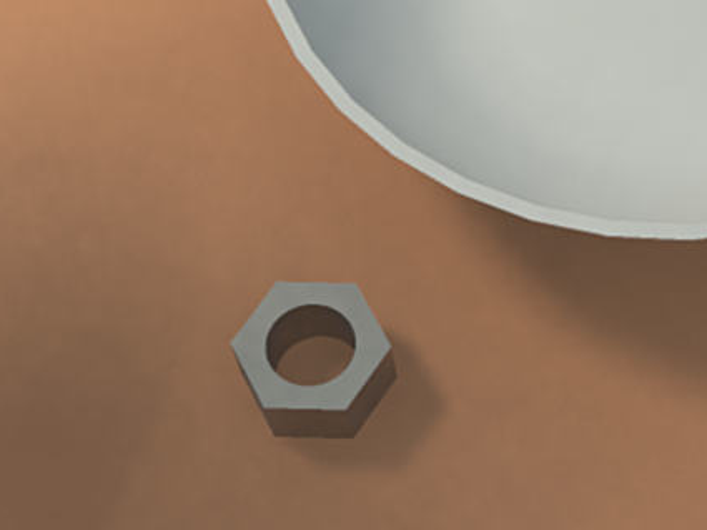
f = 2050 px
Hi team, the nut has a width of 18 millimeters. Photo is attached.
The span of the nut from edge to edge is 18 millimeters.
